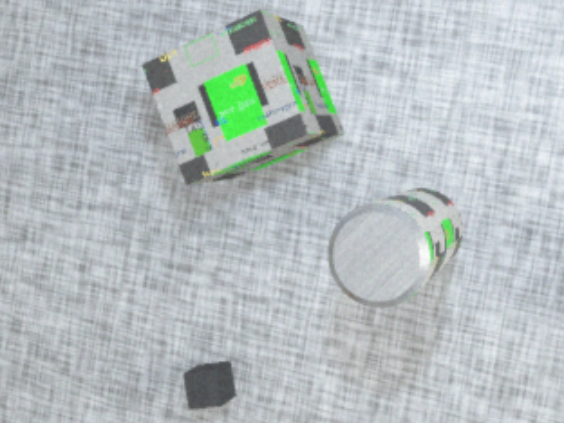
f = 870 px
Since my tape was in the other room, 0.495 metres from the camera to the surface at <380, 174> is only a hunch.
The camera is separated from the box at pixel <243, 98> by 0.509 metres.
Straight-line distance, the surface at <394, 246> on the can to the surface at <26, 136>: 0.338 metres.
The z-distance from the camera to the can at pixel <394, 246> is 0.433 metres.
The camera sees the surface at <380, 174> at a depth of 0.569 metres.
